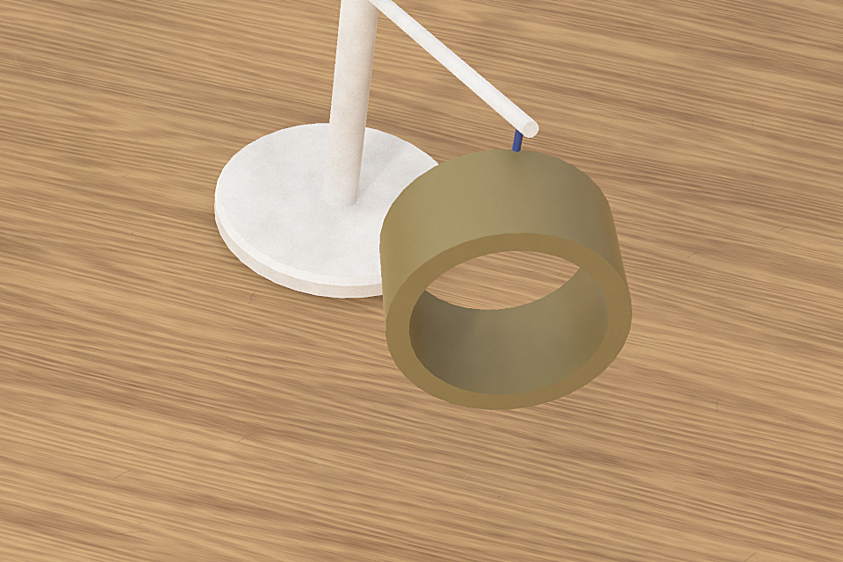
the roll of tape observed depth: 0.727 meters
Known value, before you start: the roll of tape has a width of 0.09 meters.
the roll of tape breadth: 0.09 meters
